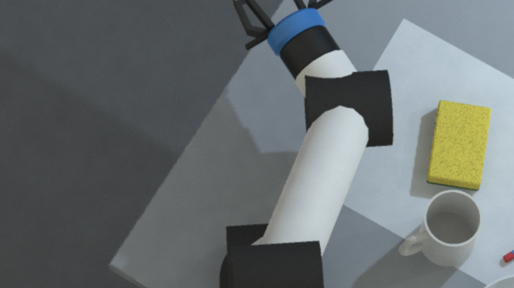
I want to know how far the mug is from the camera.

4.05 metres

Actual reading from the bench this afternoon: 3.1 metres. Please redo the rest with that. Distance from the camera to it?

3.1 metres

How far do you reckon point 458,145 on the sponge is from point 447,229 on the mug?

0.09 metres

